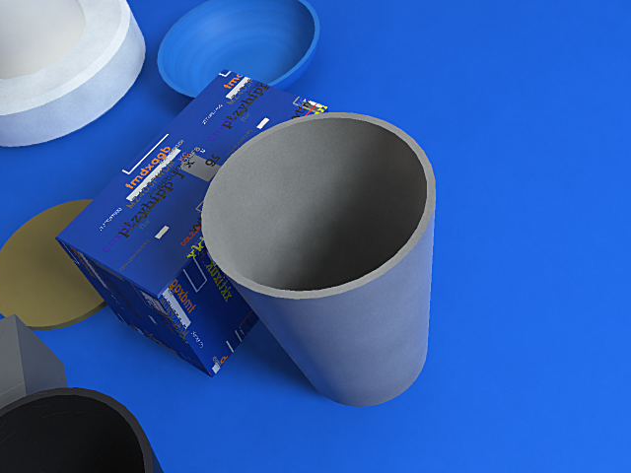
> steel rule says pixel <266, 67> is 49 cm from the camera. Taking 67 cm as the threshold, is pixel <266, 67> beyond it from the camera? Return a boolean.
false
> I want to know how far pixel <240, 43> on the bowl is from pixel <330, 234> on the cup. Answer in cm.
21 cm
